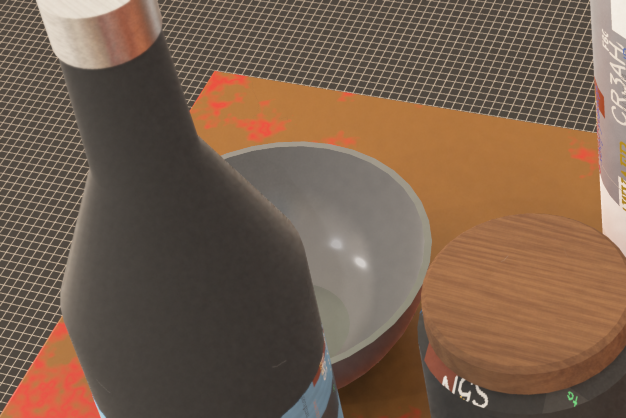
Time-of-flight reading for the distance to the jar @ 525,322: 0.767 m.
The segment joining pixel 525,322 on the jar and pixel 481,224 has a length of 0.062 m.
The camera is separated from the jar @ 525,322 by 0.767 m.
